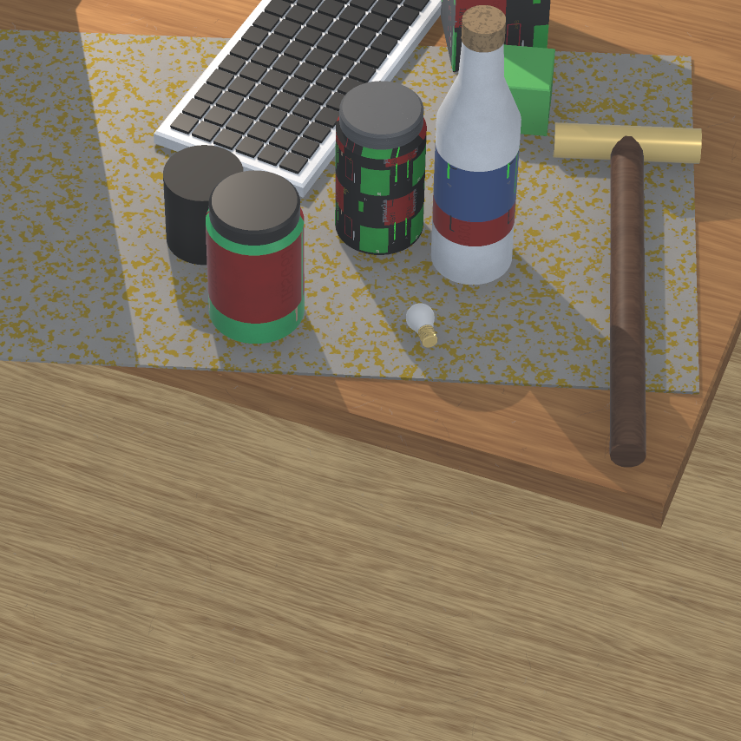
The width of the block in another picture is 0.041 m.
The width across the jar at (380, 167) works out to 0.06 m.
